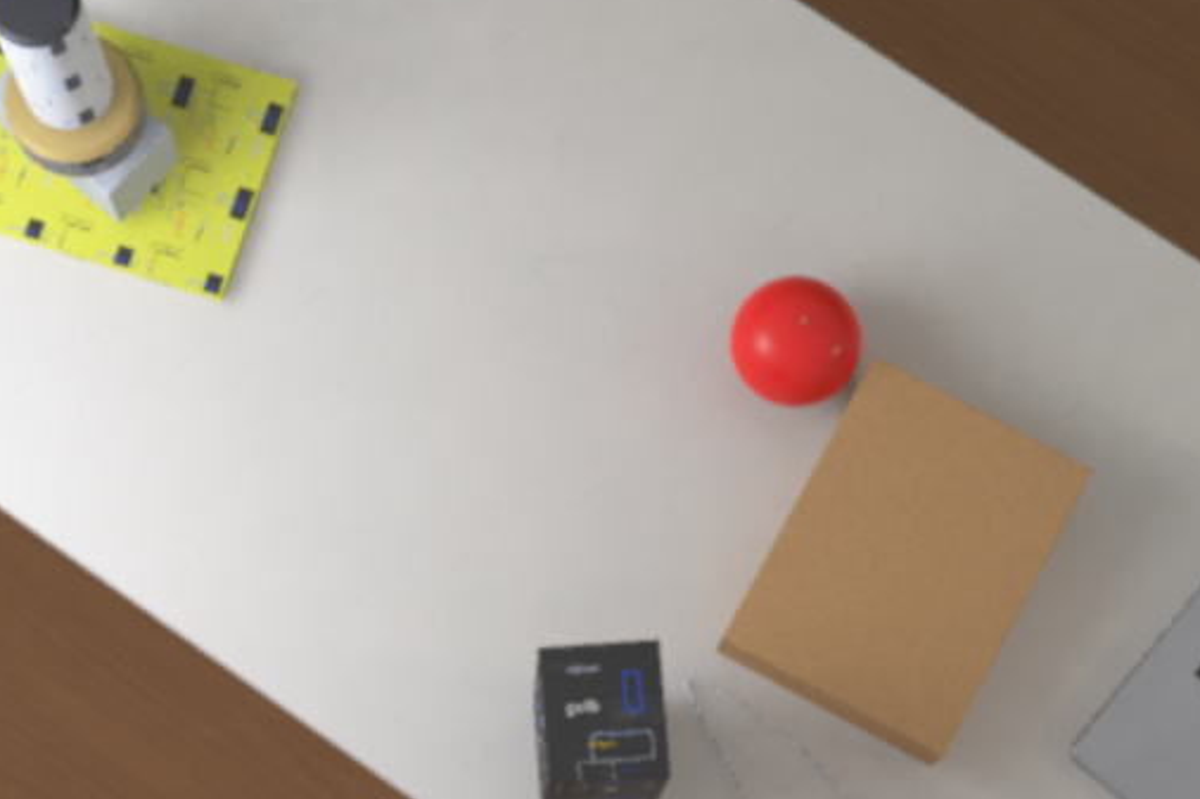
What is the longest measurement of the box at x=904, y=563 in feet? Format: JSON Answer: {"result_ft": 0.7}
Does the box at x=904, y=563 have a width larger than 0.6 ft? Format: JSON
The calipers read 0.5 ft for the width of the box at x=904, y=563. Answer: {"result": false}
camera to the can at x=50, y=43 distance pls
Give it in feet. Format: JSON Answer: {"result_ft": 5}
